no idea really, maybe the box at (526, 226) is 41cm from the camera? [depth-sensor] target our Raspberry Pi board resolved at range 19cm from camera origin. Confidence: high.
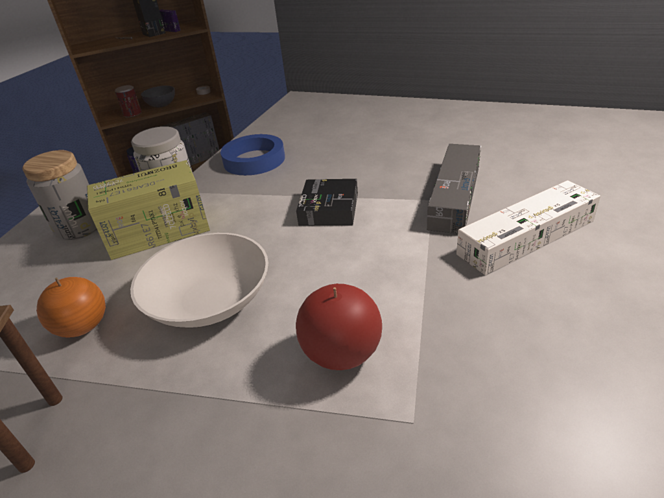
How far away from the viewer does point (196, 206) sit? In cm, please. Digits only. 65
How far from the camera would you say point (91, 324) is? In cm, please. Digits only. 52
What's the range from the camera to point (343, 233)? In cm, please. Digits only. 64
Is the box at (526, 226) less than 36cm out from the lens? No.
